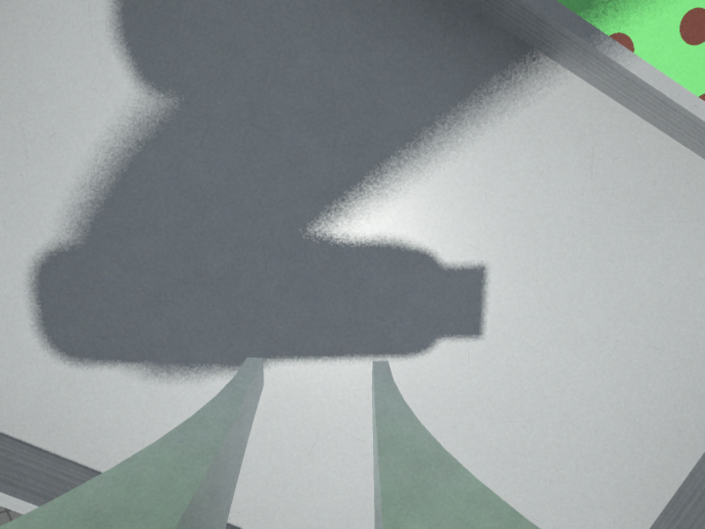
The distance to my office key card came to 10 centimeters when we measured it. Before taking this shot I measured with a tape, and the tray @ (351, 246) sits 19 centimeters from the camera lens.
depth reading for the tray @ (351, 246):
19 centimeters
